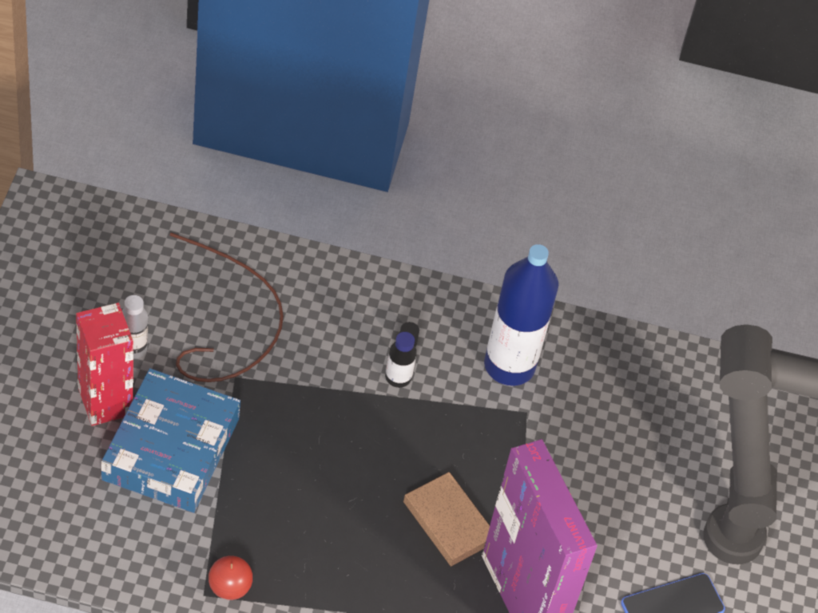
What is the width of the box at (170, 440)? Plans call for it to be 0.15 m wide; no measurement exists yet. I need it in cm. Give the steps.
Depth: about 342.8 cm
Edge pixels: (124, 417), (217, 462)
Span in pixels = sqrt((217 - 124)^2 + (462 - 417)^2) = 103 px
Focal length: about 2180 px
Actual span = depth * span in pixels / focal length = 342.8 * 103 / 2180 = 16.2 cm
